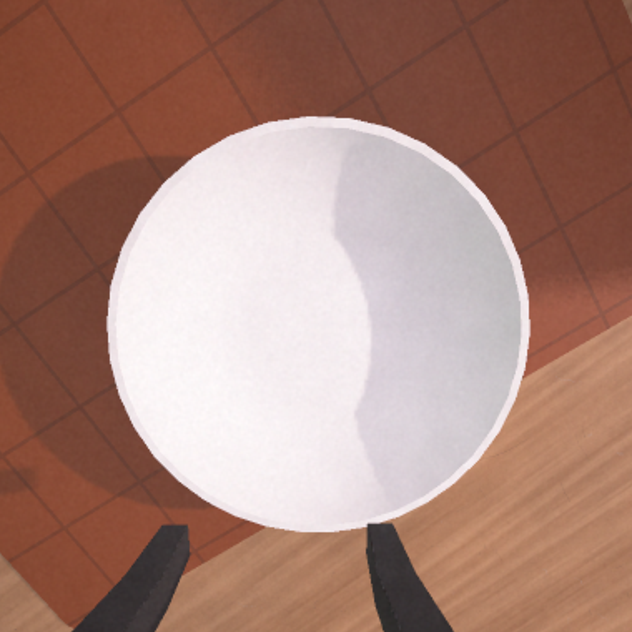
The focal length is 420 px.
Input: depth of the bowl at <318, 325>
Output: Around 17.7 cm.
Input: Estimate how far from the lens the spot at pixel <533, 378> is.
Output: Roughly 18.8 cm.
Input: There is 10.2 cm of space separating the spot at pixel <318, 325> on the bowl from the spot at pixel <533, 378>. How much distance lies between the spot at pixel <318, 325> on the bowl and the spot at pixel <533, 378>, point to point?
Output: It comes to 10.2 cm.
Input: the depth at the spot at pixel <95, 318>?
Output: The camera is 17.9 cm from the spot at pixel <95, 318>.
